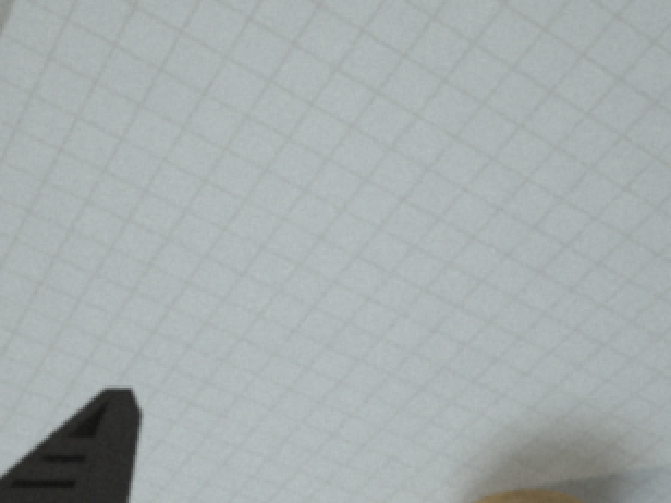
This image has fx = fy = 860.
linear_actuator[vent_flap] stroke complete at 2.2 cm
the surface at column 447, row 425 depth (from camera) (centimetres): 26.5
